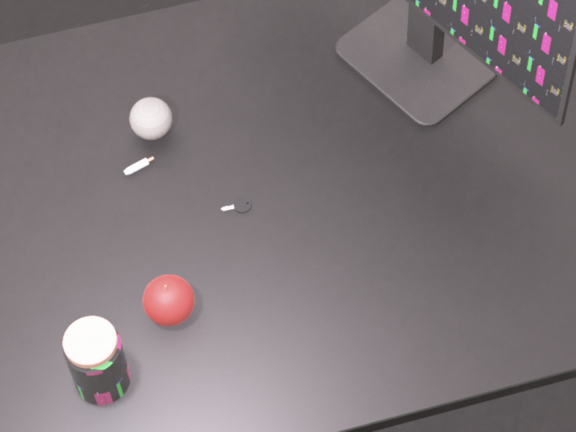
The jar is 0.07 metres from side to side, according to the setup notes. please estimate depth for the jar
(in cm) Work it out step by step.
Physical span ≈ 7.0 cm (from the question)
Edge pixels: (69, 369), (123, 351)
Span in the image = √((123 - 69)² + (369 - 351)²) = 57 px
Focal length ≈ 1450 px
Distance from the camera = focal length · physical span / span in the image = 1450 · 7.0 / 57 = 178.1 cm
